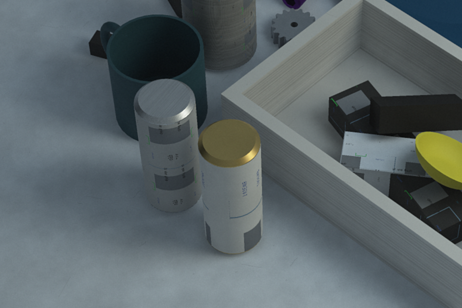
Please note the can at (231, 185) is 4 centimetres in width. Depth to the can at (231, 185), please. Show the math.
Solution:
True size = 4.0 cm (given)
Edges: (201, 187), (261, 185)
Size in the image = sqrt((261 - 201)**2 + (187 - 185)**2) = 60 px
Focal length ~ 1330 px
Distance = focal length * true size / size in the image = 1330 * 4.0 / 60 = 88.7 cm
